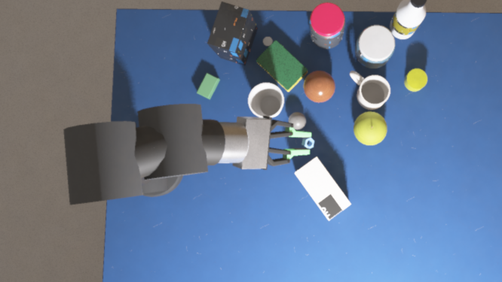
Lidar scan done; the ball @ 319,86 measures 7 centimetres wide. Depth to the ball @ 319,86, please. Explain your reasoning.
True span ≈ 7.0 cm, as given
Opposite edges: (304, 86), (335, 86)
Span in pixels = 335 - 304 = 31 px
Focal length ≈ 580 px
Distance from the camera = focal length × true span / span in pixels = 580 × 7.0 / 31 = 131.0 cm
